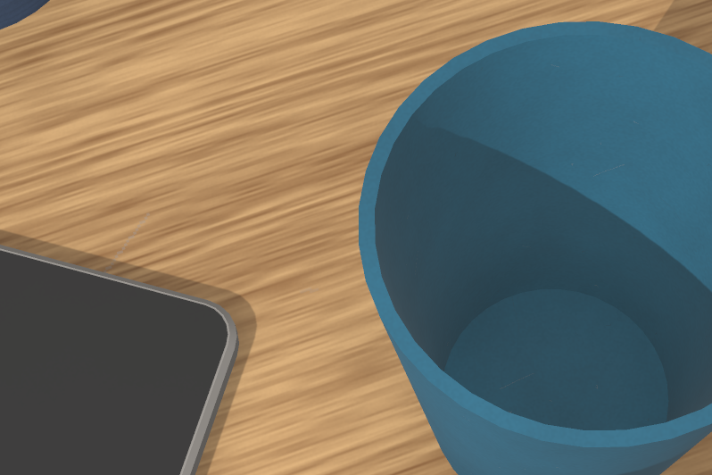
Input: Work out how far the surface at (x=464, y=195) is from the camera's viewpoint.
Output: 13.2 inches.
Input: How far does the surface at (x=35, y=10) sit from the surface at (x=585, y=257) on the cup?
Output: 6.5 inches.
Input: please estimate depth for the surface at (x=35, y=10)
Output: 16.9 inches.
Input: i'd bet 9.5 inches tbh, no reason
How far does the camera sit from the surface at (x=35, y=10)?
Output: 16.9 inches.
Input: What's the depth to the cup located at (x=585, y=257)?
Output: 14.6 inches.
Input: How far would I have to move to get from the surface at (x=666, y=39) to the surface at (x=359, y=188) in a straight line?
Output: 4.7 inches.
